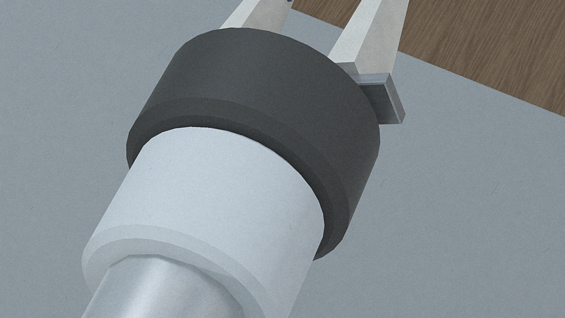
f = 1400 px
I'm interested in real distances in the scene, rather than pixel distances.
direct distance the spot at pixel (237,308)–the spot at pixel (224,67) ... 8 cm
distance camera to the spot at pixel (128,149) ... 48 cm
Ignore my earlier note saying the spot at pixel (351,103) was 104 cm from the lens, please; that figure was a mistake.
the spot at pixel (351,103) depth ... 47 cm
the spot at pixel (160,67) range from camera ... 90 cm
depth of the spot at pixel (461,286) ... 81 cm
